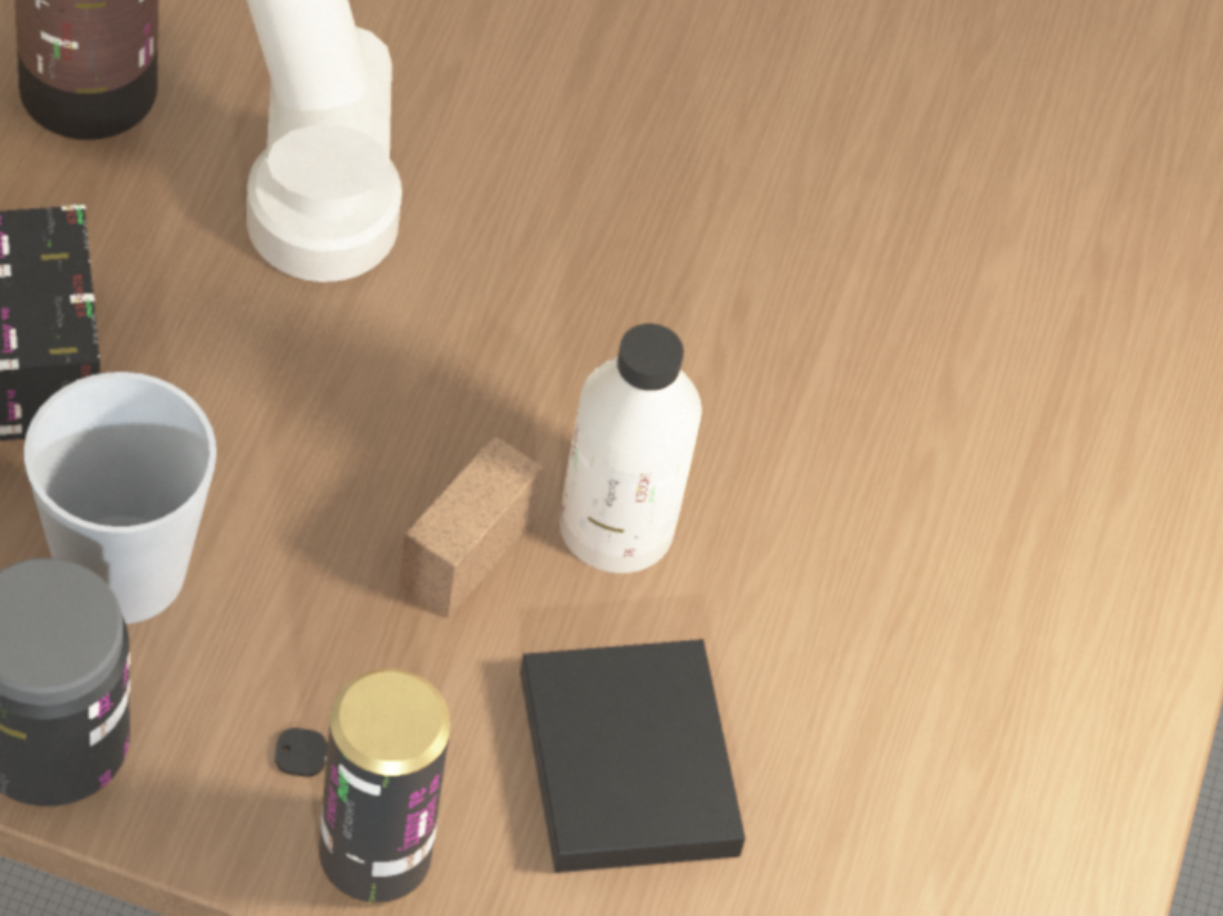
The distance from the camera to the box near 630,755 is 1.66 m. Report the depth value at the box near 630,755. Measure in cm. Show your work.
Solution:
Distance ≈ 166.0 cm (your figure)
Answer: 166.0 cm
